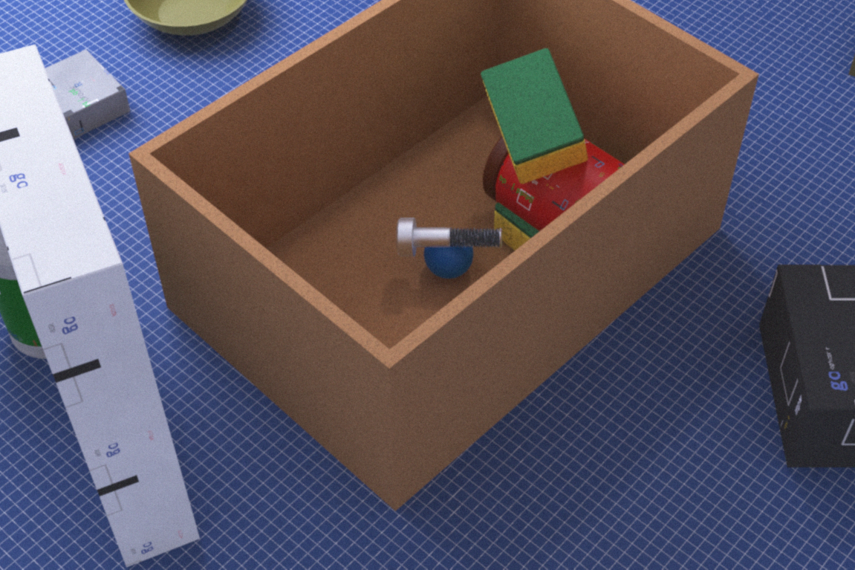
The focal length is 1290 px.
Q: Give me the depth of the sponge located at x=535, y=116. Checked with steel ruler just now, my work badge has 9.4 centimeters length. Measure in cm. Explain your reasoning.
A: Actual span ≈ 9.3 cm
Edge pixels: (514, 59), (556, 171)
Span in the image = √((556 - 514)² + (171 - 59)²) = 120 px
Depth = focal length · actual span / span in the image = 1290 · 9.3 / 120 = 100.0 cm
